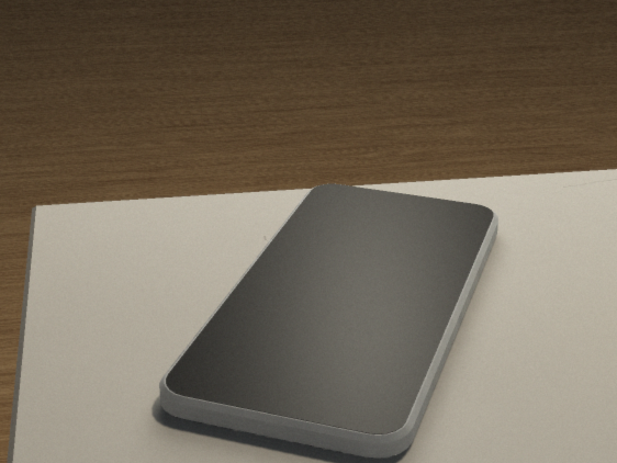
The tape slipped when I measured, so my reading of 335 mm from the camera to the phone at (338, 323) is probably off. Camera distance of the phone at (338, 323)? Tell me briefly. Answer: Along the camera's viewing axis, the phone at (338, 323) is 371 mm out.
